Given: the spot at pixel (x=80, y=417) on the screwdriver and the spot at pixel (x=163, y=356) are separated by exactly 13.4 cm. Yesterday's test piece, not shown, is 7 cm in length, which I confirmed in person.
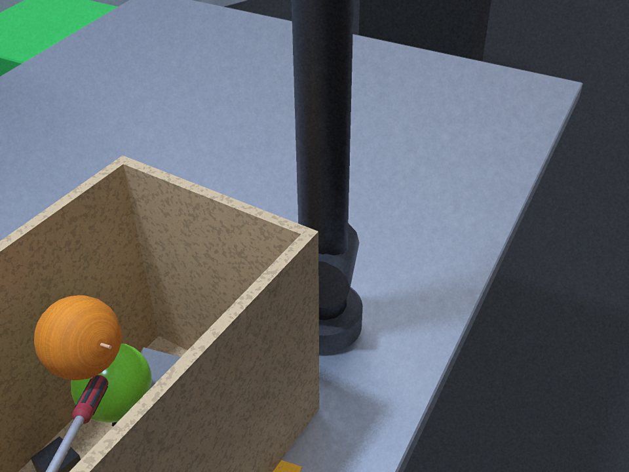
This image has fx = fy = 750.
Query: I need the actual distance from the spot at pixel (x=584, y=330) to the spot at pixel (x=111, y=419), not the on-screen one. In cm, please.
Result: 147.9 cm
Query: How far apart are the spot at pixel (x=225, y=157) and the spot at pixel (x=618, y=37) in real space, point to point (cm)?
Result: 250.1 cm
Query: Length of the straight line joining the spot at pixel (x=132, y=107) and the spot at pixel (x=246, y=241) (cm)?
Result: 57.2 cm
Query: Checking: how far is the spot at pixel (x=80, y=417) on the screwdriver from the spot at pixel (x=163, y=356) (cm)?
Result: 13.4 cm
